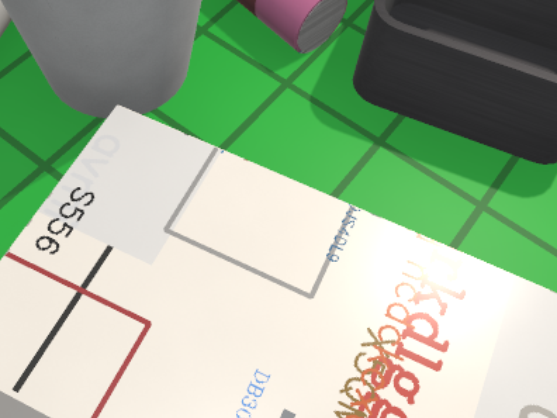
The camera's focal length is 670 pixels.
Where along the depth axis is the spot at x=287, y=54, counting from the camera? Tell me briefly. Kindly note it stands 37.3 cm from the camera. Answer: According to the information above, 37.3 cm.
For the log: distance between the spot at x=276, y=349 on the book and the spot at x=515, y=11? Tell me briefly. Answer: I get 24.2 cm.
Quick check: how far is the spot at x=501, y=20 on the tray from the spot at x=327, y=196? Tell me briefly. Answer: Straight line: 17.3 cm.
